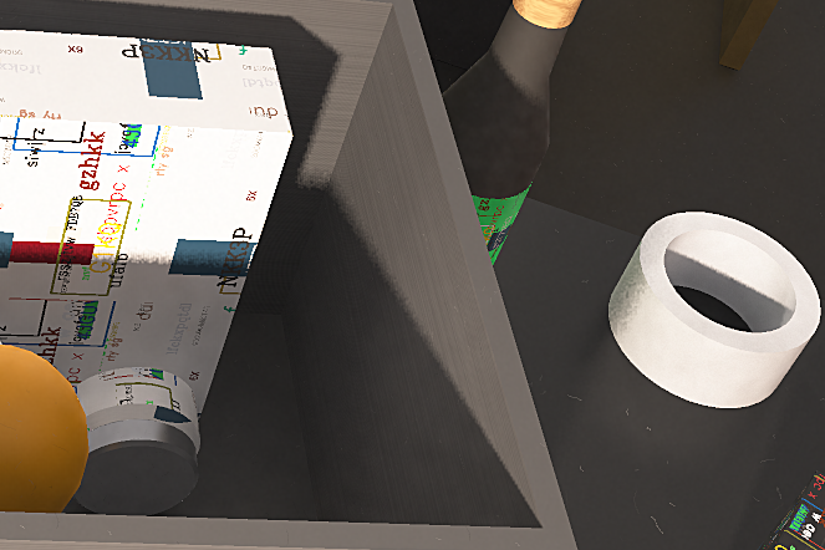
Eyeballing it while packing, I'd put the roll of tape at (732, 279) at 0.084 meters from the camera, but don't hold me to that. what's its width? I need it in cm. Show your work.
Depth ≈ 94.4 cm
Opposite edges: (630, 263), (796, 358)
Size in pixels = √((796 − 630)² + (358 − 263)²) = 191 px
Focal length ≈ 1730 px
Physical size = depth × size in pixels / focal length = 94.4 × 191 / 1730 = 10.4 cm
